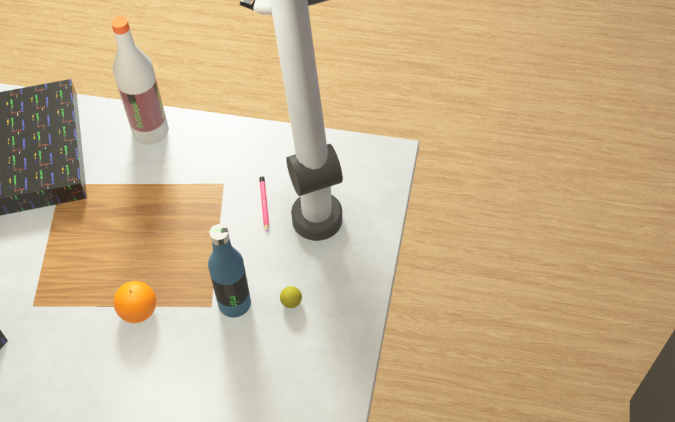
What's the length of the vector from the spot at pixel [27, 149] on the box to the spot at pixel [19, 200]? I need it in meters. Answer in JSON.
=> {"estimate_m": 0.12}
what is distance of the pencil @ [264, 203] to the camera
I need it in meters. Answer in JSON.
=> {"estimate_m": 1.74}
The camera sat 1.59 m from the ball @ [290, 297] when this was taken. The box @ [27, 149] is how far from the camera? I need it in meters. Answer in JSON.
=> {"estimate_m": 1.78}
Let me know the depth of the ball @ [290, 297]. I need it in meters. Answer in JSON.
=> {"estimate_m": 1.59}
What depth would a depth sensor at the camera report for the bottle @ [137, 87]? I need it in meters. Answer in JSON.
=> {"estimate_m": 1.71}
